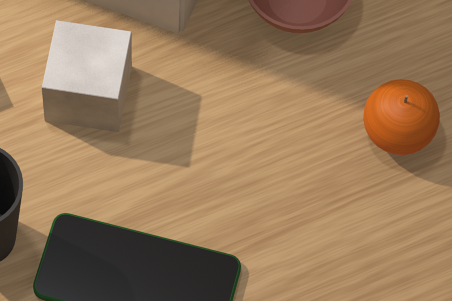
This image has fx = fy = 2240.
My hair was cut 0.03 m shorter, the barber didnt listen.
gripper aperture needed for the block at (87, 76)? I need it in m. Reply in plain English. The block at (87, 76) has a width of 0.07 m.
